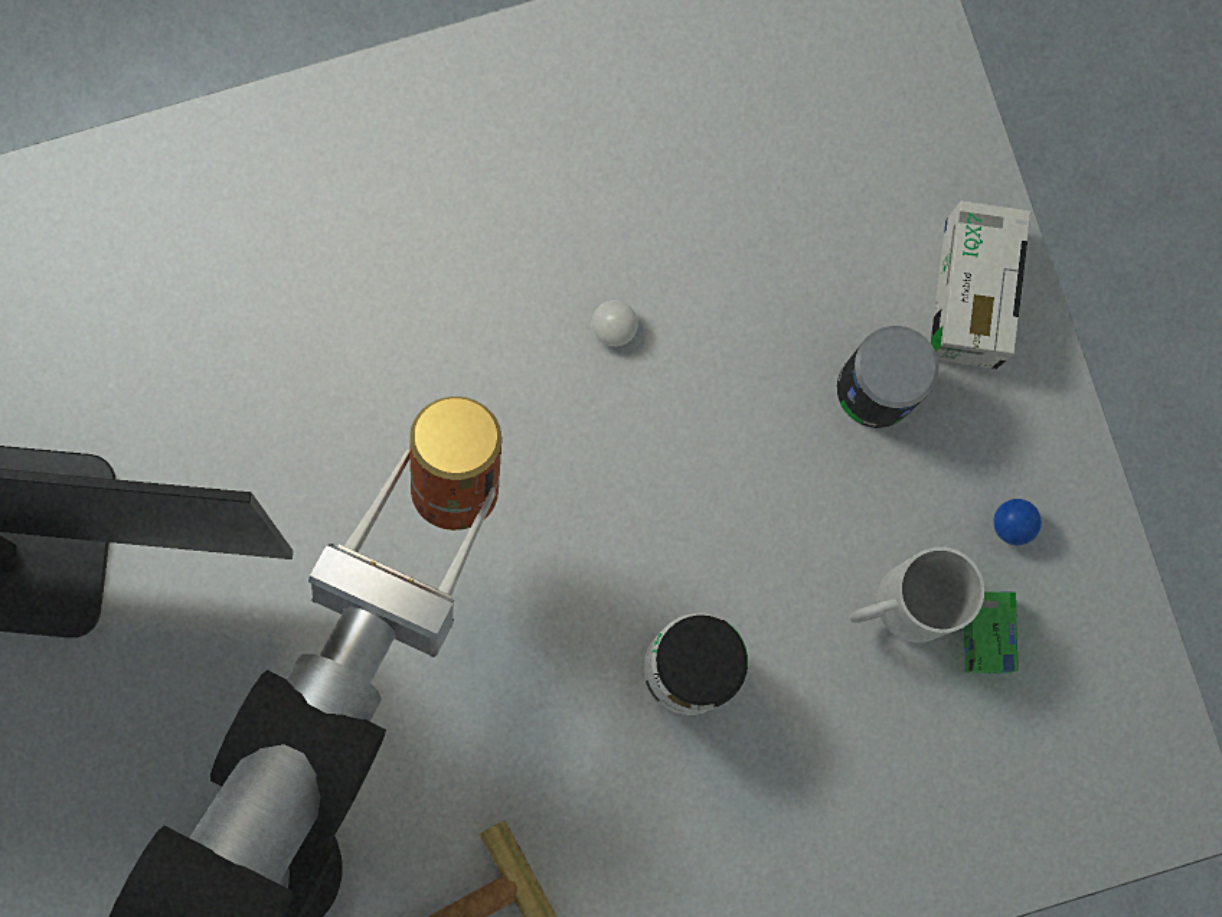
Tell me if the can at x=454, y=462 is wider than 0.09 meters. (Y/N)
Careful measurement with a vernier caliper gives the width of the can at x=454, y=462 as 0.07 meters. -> N.
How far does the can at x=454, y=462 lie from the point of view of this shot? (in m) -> 1.77 meters.
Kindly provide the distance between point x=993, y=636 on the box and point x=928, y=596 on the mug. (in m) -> 0.07 meters.
